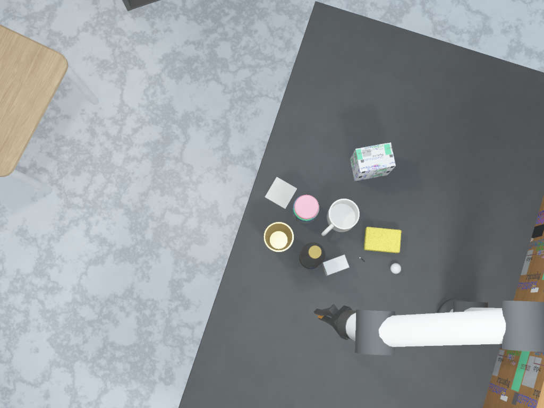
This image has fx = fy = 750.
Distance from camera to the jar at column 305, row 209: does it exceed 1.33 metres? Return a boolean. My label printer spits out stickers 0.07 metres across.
true

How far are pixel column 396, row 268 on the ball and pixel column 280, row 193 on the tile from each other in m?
0.36 metres

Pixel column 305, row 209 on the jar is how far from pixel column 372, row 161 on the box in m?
0.21 metres

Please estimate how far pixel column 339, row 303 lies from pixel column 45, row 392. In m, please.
1.3 metres

